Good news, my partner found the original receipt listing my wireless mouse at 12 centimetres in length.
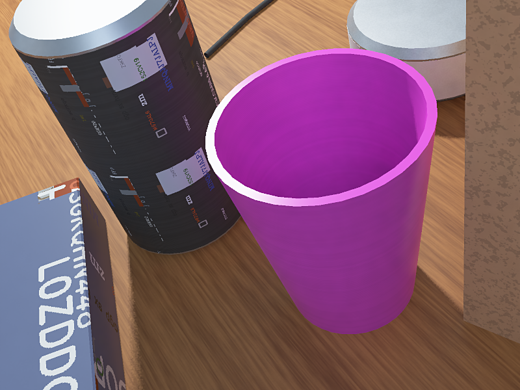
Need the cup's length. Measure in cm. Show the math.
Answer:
Depth ≈ 23.9 cm
Edge pixels: (297, 307), (332, 49)
Size in the image = √((332 − 297)² + (307 − 49)²) = 260 px
Focal length ≈ 630 px
True size = depth × size in the image ÷ focal length = 23.9 × 260 ÷ 630 = 9.9 cm
